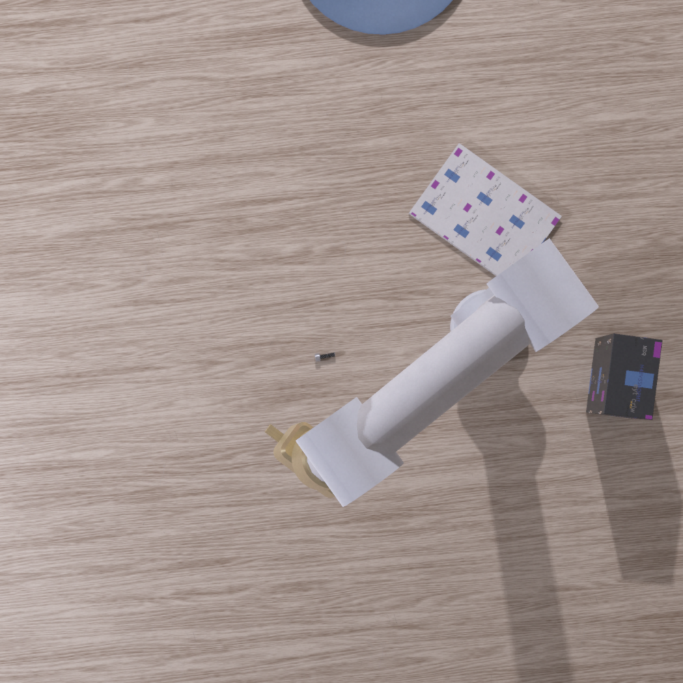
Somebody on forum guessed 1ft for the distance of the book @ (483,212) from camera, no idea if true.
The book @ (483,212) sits 8.1ft from the camera.
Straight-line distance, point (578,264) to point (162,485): 2.2ft.
